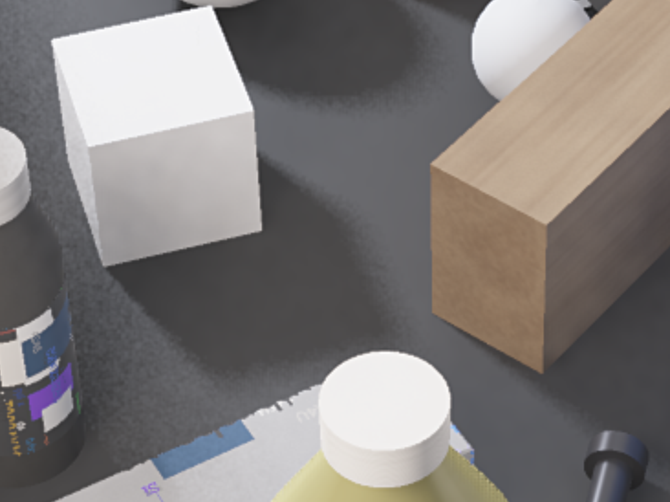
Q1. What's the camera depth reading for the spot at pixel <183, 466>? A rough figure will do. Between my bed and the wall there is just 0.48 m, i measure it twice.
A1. 0.81 m

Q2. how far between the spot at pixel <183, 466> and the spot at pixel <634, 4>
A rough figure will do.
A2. 0.22 m

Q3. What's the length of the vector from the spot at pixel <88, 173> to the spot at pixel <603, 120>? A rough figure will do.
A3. 0.17 m

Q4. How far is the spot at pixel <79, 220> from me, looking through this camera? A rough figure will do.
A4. 0.94 m

